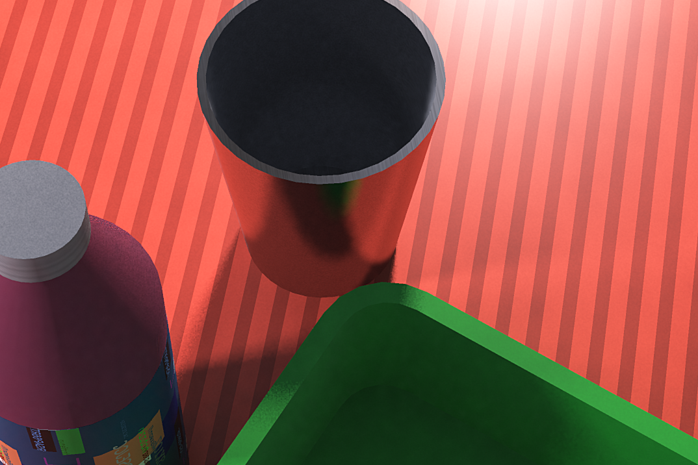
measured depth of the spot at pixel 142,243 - 69.7 cm
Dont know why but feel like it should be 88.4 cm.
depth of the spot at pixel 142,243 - 69.7 cm
